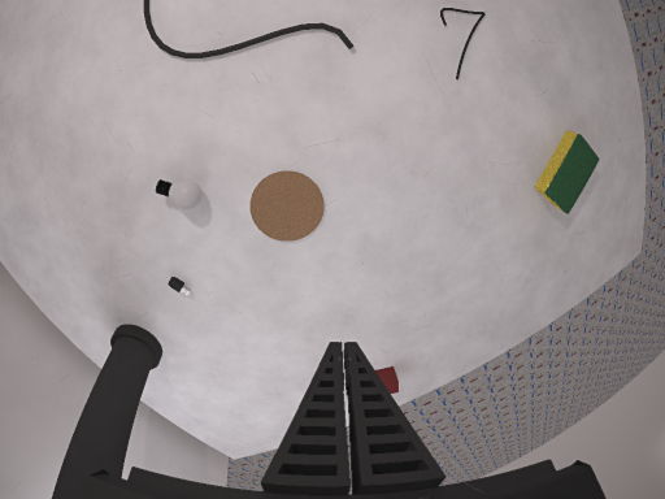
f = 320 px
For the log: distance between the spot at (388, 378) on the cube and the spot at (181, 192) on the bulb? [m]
0.417 m
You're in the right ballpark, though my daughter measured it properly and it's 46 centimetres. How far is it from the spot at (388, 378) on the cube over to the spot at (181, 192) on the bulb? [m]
0.46 m
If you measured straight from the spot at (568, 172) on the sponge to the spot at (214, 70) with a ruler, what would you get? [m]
0.499 m
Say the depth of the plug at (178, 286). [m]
0.421 m
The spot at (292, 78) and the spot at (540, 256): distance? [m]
0.495 m
